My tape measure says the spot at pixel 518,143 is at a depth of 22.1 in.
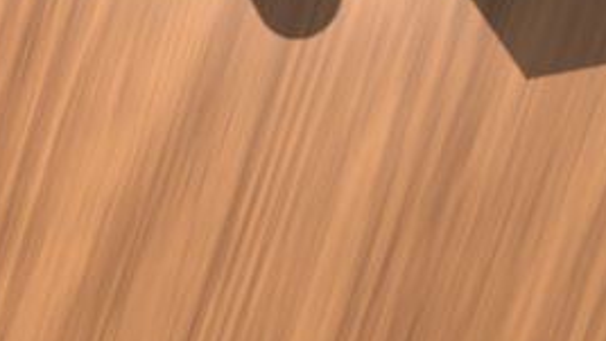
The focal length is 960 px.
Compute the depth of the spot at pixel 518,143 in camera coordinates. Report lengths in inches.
22.1

